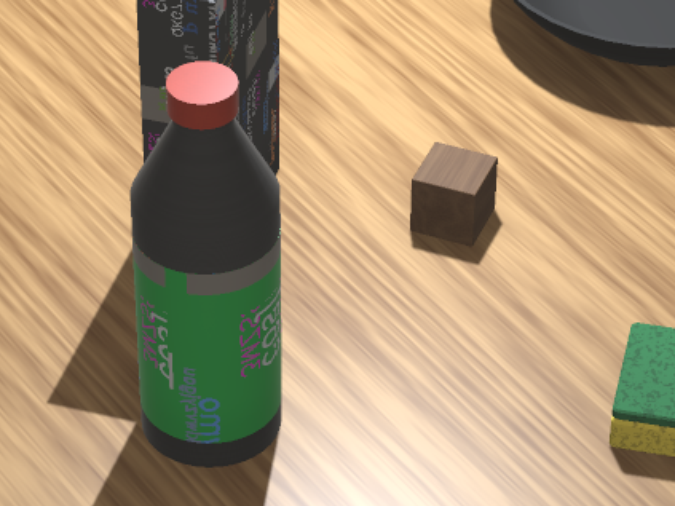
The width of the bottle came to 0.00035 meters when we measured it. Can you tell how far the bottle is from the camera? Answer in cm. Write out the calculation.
0.00035 meters can't be right, so I'll go by the picture.
Actual span: about 6.2 cm
Opposite edges: (135, 264), (280, 263)
Apparent span = sqrt((280 - 135)^2 + (264 - 263)^2) = 145 px
Focal length: about 2850 px
Distance = focal length * actual span / apparent span = 2850 * 6.2 / 145 = 121.9 cm
